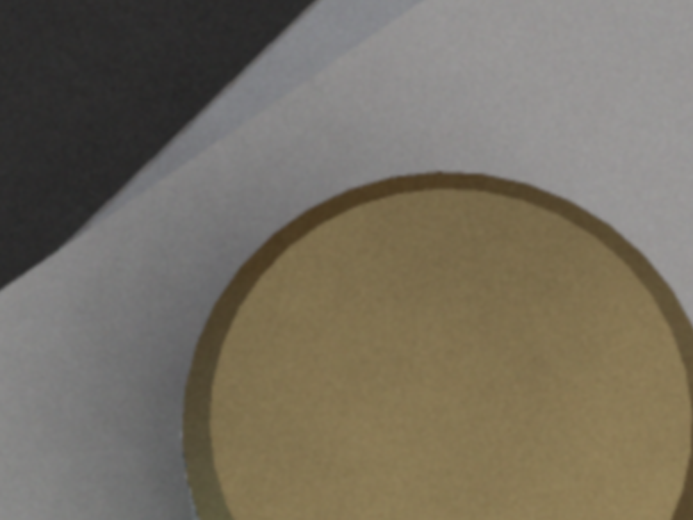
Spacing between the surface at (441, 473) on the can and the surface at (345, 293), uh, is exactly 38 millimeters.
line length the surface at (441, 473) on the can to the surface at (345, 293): 38 millimeters
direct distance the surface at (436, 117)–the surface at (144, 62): 1630 millimeters
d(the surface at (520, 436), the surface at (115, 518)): 168 millimeters
